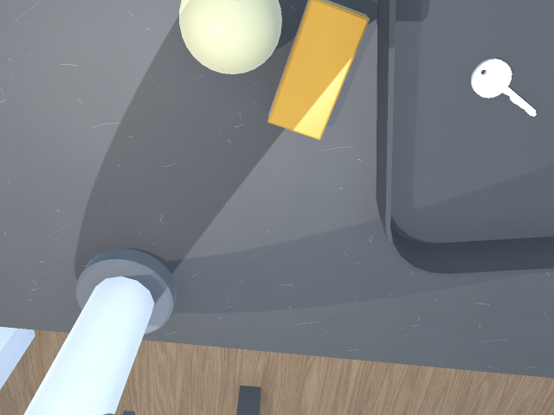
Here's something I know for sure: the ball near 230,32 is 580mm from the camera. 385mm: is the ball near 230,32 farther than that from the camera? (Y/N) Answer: Y
